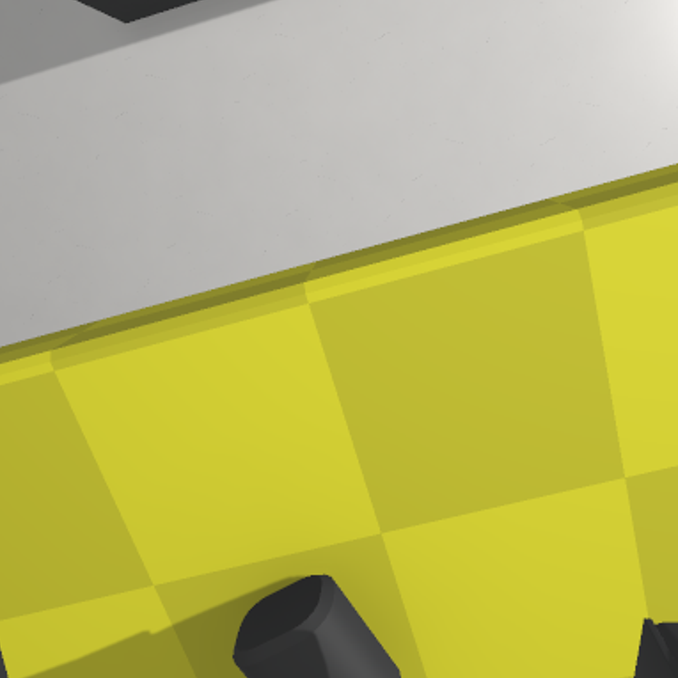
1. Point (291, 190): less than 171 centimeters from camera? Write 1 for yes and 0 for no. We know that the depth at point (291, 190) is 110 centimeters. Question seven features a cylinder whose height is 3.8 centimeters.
1.
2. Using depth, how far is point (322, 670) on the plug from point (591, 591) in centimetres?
7.5 centimeters.
